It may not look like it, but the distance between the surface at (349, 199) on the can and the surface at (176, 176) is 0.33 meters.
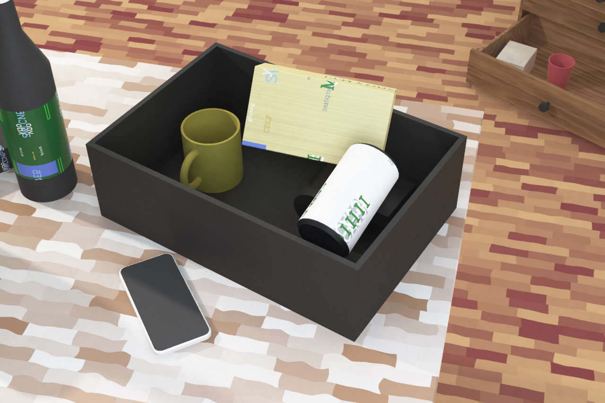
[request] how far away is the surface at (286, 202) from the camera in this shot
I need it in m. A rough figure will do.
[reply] Roughly 1.19 meters
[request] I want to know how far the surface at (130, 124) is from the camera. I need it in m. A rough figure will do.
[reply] Roughly 1.14 meters
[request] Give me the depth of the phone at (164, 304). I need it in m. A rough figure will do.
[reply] Roughly 1.05 meters
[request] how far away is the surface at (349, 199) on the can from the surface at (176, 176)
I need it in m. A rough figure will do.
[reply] 0.33 meters
